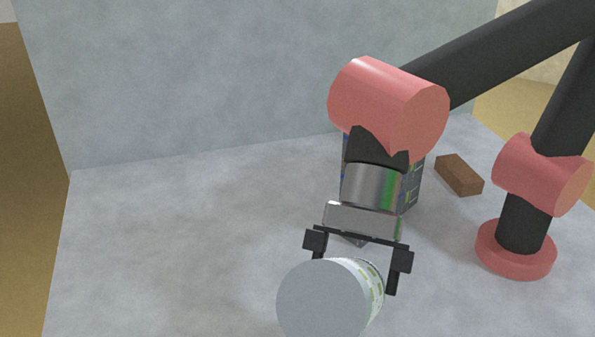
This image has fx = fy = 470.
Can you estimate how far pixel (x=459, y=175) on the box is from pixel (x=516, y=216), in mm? approx 228 millimeters
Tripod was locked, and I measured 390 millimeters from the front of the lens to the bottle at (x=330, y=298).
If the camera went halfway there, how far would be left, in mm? Going by the figure you gave, it's 195 millimeters.
